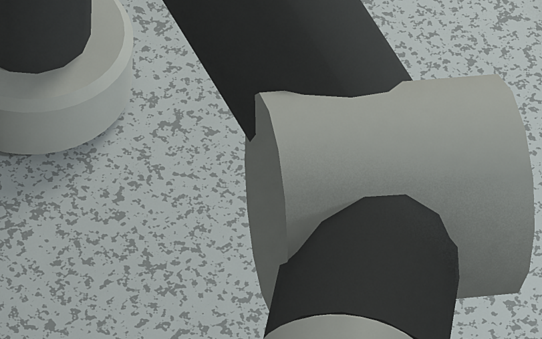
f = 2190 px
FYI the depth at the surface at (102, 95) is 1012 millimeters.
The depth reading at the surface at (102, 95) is 1012 millimeters.
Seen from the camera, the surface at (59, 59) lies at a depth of 1007 millimeters.
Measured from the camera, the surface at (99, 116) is 1022 millimeters away.
